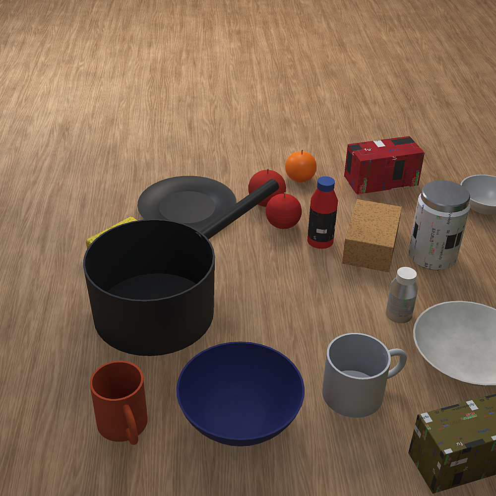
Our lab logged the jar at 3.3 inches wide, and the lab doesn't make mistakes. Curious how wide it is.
3.3 inches
